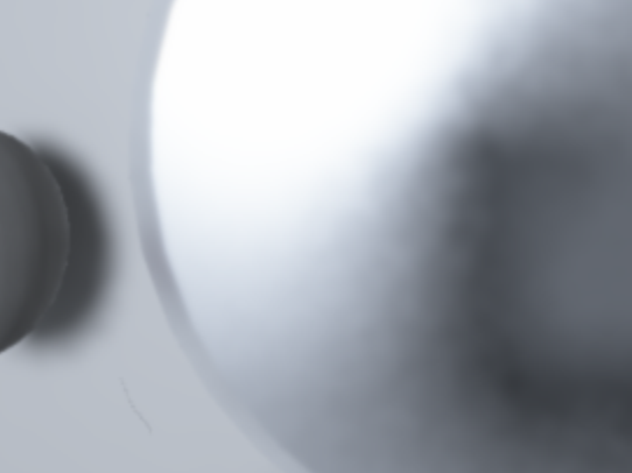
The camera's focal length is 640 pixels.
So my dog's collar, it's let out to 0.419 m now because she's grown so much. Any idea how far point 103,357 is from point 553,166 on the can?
0.158 m
